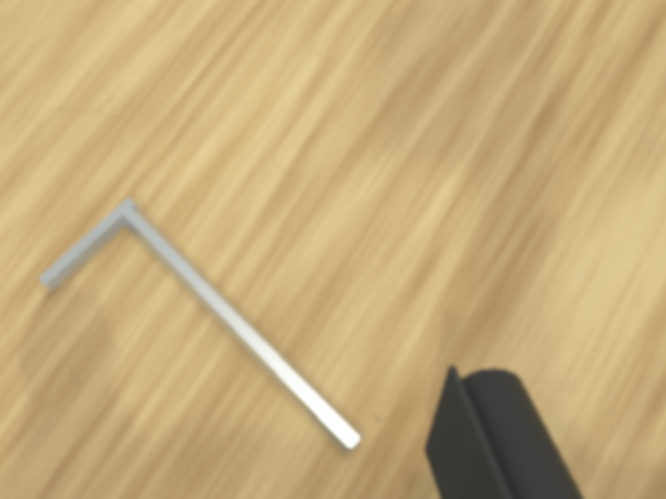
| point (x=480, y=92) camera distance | 15.5 cm |
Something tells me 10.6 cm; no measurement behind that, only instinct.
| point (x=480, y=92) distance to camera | 15.5 cm |
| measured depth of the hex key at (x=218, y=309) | 13.2 cm |
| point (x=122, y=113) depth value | 15.3 cm |
